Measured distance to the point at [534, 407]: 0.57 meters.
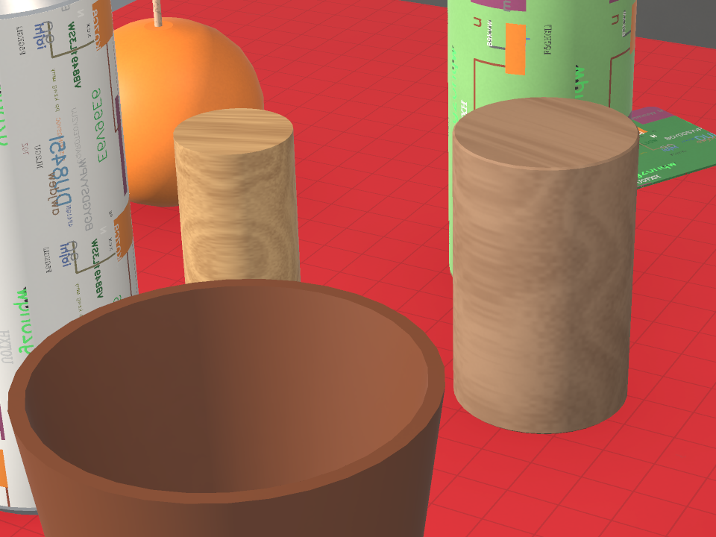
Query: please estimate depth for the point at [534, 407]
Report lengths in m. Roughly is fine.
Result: 0.57 meters
